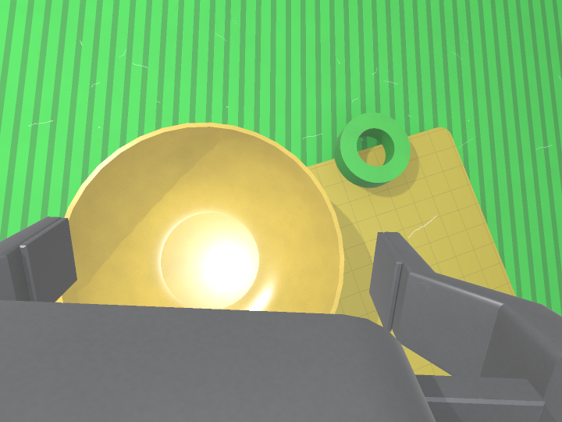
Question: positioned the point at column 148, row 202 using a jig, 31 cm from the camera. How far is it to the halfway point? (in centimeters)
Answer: That would be 15.5 cm.

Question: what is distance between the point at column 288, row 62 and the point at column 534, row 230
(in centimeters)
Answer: I get 29 cm.

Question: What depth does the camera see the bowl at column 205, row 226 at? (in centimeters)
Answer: The camera is 32.5 cm from the bowl at column 205, row 226.

